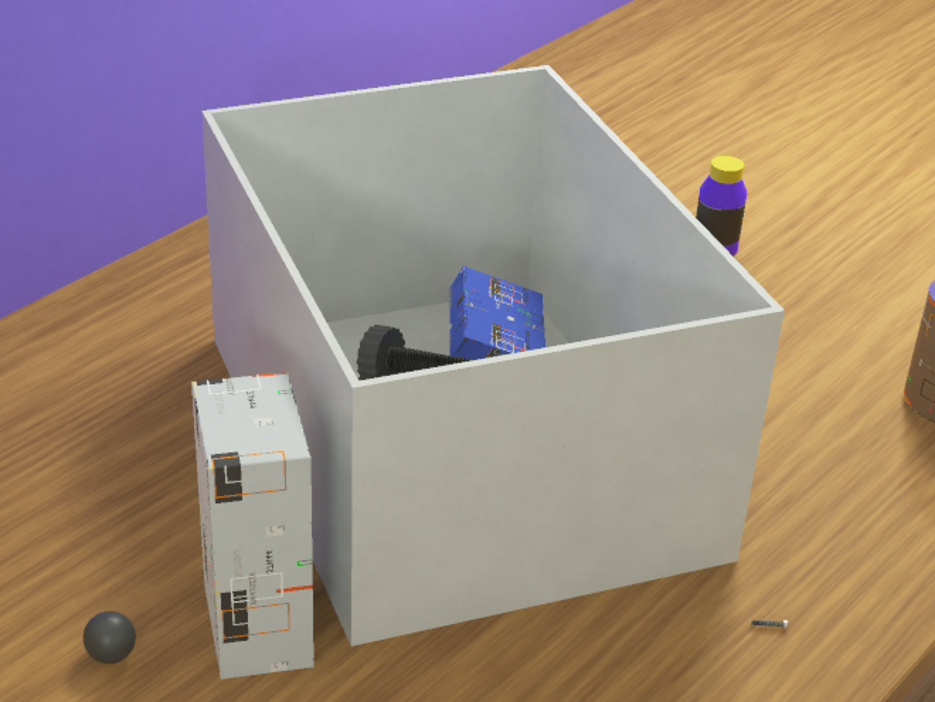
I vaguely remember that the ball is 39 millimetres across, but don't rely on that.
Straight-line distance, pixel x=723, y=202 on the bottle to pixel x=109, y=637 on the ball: 746 millimetres.
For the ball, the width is 35 millimetres.
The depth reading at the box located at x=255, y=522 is 1057 millimetres.
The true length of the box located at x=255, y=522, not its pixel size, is 203 millimetres.
